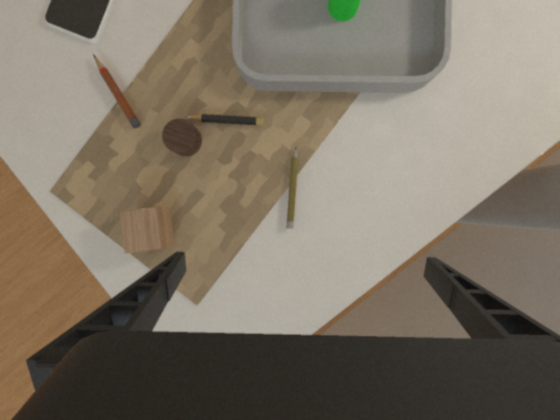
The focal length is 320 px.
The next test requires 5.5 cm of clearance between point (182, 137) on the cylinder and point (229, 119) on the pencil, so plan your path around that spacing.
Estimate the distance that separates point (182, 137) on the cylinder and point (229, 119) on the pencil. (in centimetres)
6cm
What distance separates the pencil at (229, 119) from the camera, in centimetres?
39cm
